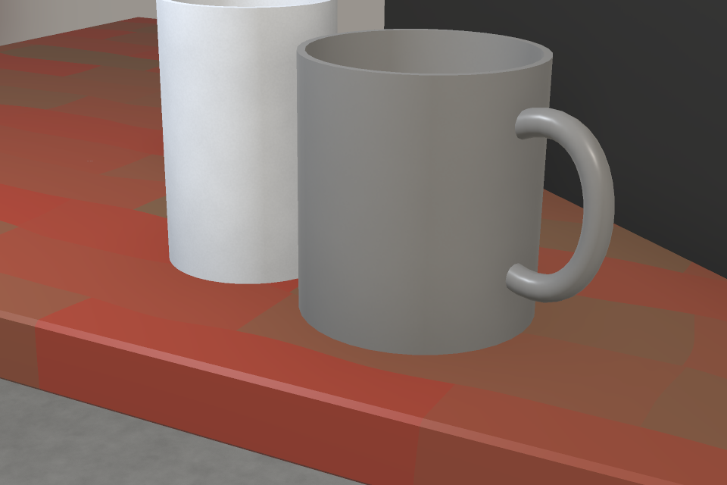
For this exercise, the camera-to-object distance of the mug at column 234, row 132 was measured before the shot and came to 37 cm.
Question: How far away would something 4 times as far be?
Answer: 148 cm.

